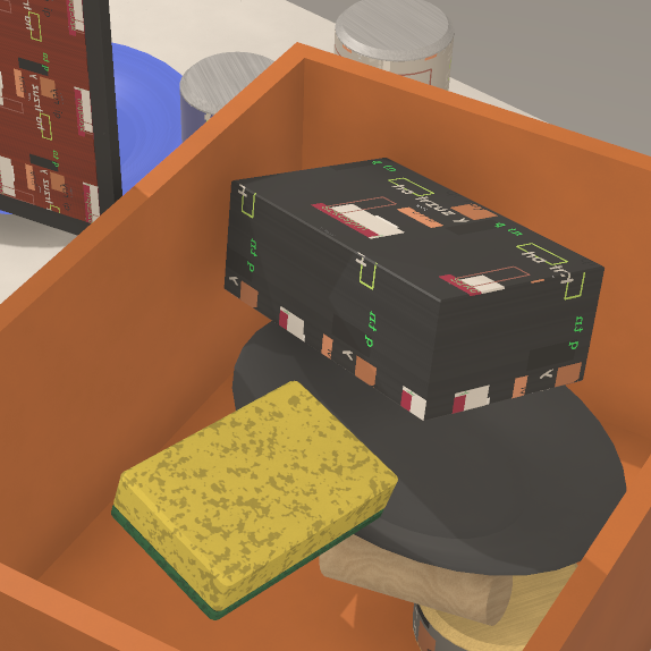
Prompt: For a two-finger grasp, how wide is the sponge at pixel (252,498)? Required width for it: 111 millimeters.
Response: 74 millimeters

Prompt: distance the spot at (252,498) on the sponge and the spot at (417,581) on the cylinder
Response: 114 millimeters

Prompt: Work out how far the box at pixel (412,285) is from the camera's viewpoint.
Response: 752 millimeters

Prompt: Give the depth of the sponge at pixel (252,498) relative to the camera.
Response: 712 millimeters

